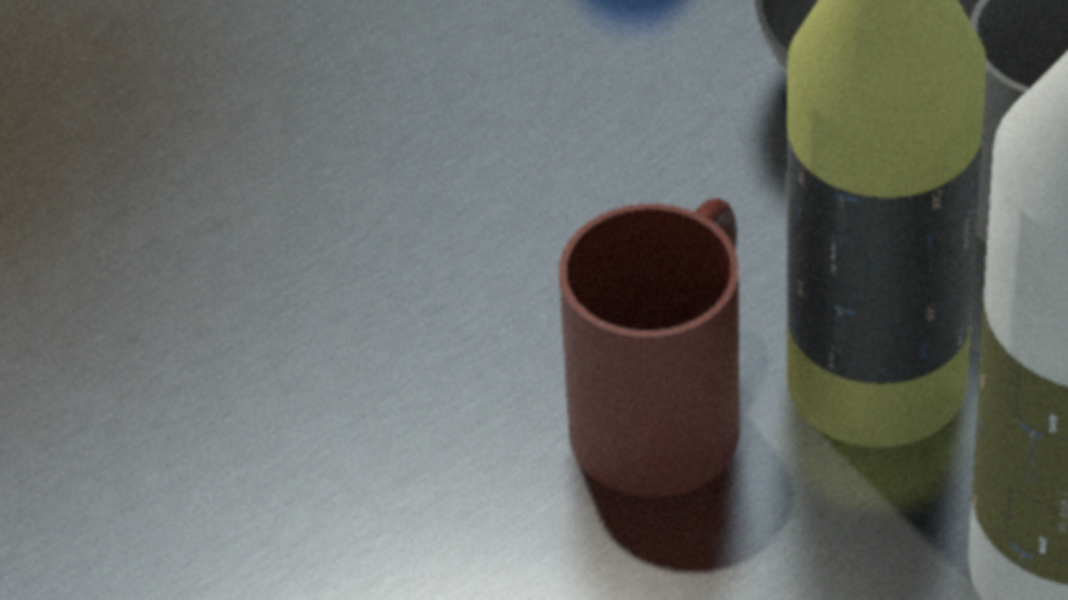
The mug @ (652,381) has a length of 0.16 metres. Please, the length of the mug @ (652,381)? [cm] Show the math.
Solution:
True size ~ 16.0 cm (your figure)
No estimate is needed, so the answer is 16.0 cm.
